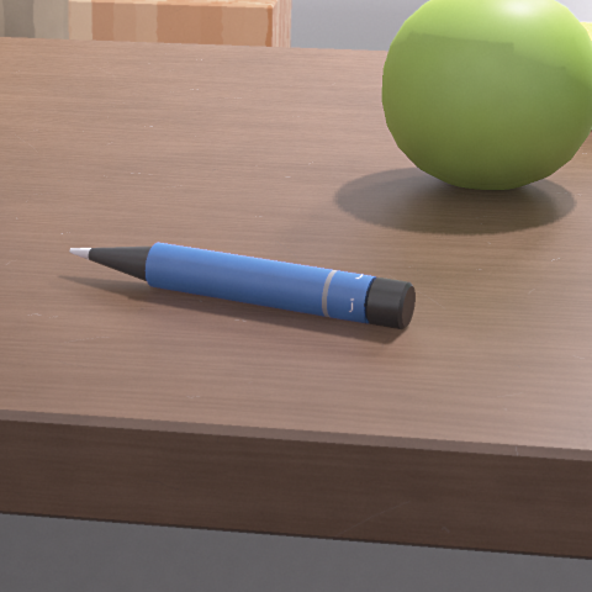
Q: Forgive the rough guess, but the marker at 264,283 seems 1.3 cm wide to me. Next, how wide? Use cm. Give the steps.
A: Distance ≈ 45.7 cm
Edges: (238, 301), (245, 257)
Span in pixels = sqrt((245 - 238)^2 + (301 - 257)^2) = 45 px
Focal length ≈ 1500 px
Real span = distance * span in pixels / focal length = 45.7 * 45 / 1500 = 1.4 cm
